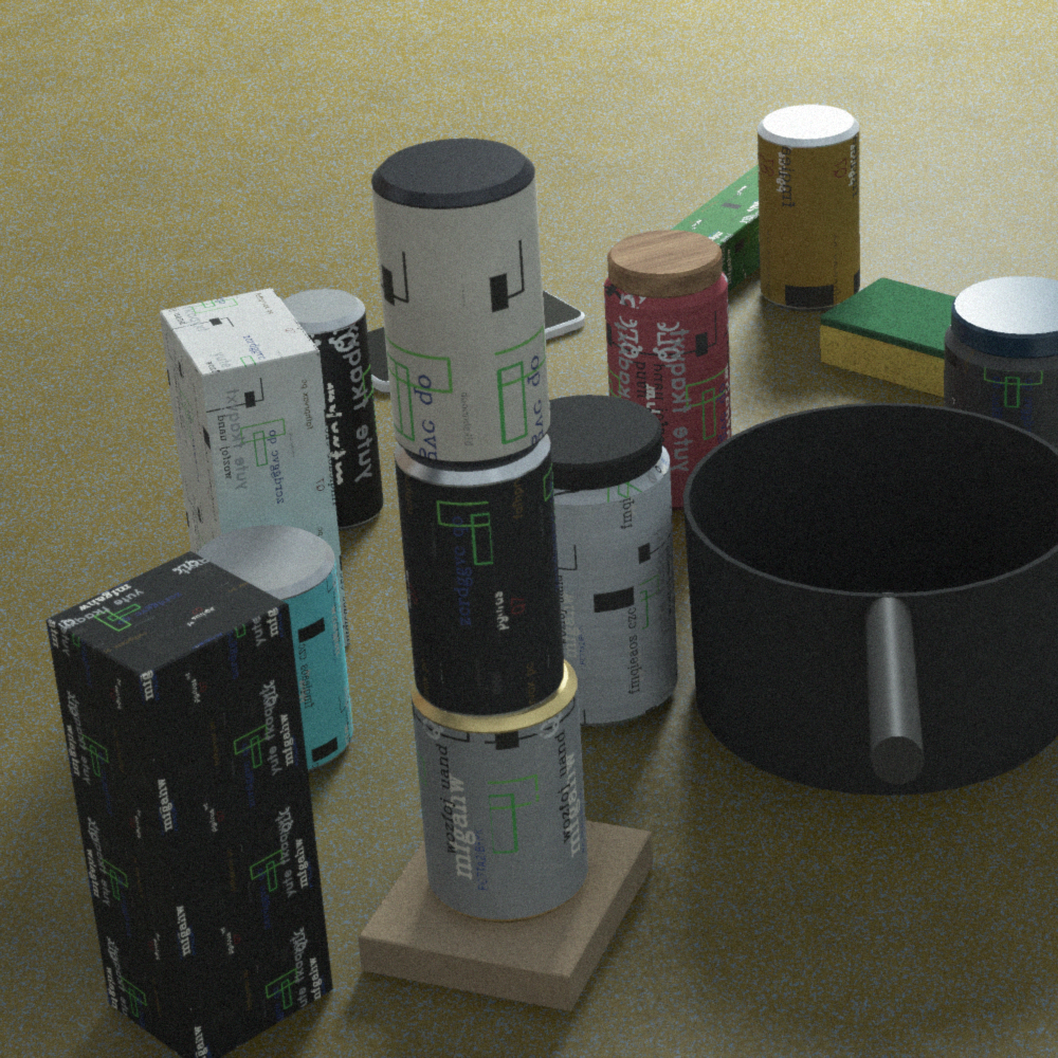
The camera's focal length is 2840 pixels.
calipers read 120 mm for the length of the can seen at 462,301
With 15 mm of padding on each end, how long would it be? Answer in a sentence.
That would be 150 mm.

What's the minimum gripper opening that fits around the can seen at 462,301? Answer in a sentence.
The physical width of the can seen at 462,301 comes out to 58 mm.

